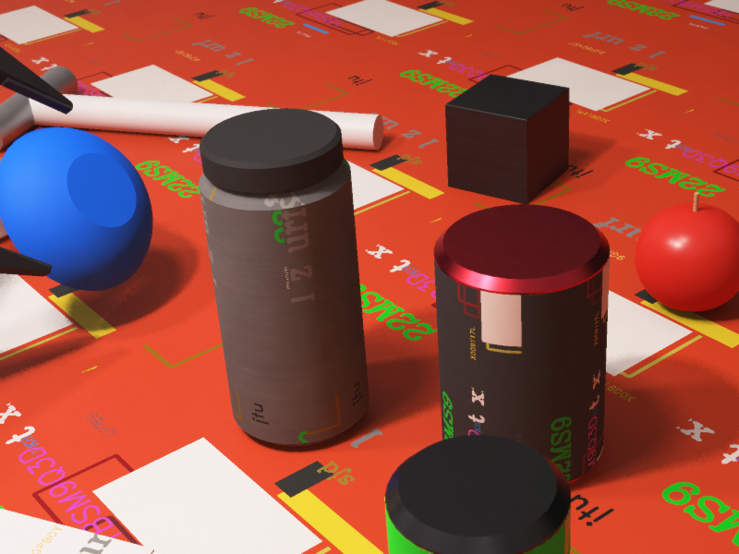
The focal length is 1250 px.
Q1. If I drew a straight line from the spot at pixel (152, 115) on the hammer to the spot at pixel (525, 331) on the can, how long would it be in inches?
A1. 19.1

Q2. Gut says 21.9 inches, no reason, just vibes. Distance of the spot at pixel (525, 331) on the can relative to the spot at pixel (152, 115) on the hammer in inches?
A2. 19.1

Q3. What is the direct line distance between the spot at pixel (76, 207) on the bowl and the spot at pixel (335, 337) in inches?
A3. 6.9

